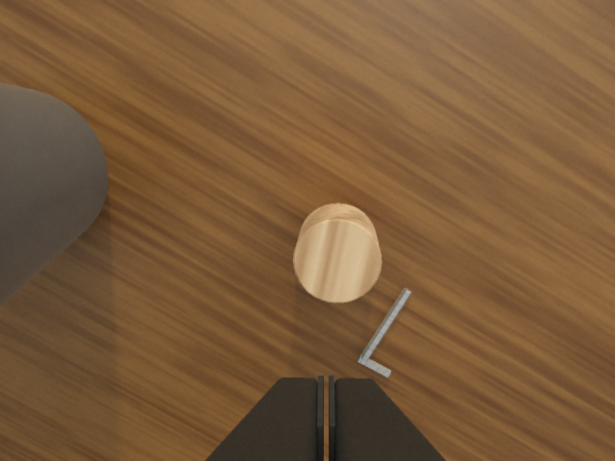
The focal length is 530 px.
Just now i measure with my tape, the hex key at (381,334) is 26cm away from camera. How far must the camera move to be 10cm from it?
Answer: Going by the figure you gave, it's 16cm.
